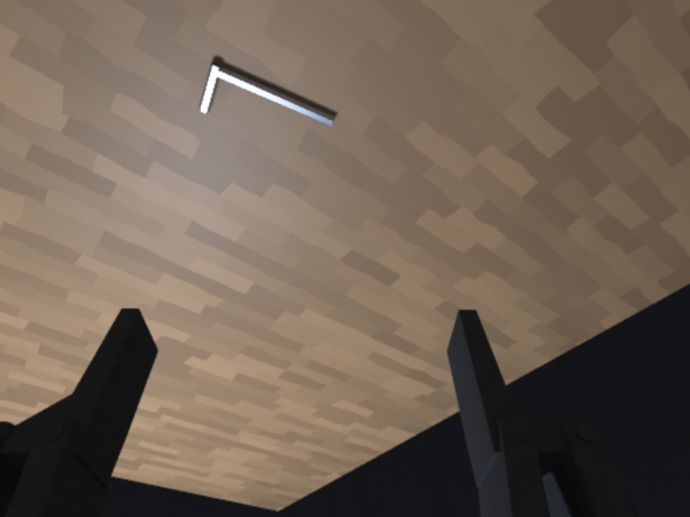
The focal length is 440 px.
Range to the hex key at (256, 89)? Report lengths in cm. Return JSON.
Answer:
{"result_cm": 26.9}
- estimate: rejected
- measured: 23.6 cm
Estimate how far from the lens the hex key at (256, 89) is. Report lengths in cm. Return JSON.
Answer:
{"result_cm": 23.6}
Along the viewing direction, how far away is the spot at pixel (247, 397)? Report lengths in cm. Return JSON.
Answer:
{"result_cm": 46}
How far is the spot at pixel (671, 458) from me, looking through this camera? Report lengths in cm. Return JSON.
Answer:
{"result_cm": 194.8}
